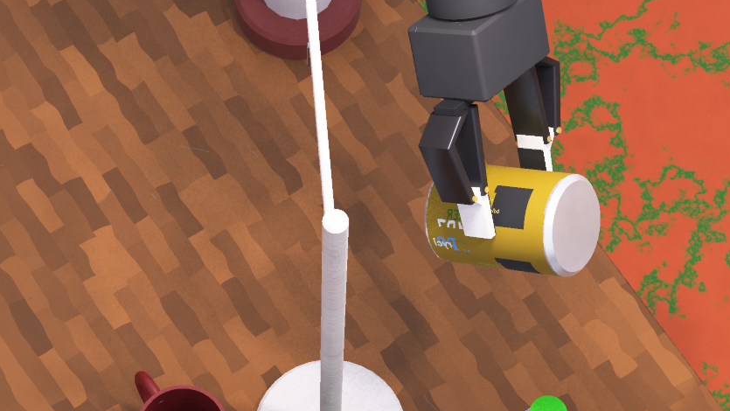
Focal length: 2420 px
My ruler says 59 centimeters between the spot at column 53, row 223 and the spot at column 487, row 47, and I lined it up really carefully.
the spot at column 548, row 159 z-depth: 176 centimeters
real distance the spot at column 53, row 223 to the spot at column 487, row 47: 59 centimeters
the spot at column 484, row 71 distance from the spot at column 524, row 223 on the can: 12 centimeters
